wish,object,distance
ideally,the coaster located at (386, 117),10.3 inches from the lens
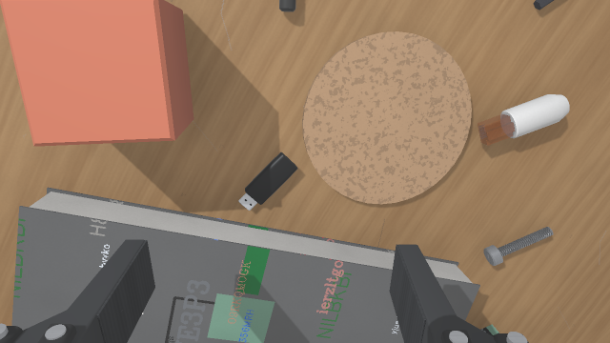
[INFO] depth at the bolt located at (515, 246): 9.2 inches
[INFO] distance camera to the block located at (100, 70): 5.3 inches
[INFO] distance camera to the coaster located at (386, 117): 8 inches
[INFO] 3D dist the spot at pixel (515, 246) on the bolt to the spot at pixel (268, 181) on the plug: 6.1 inches
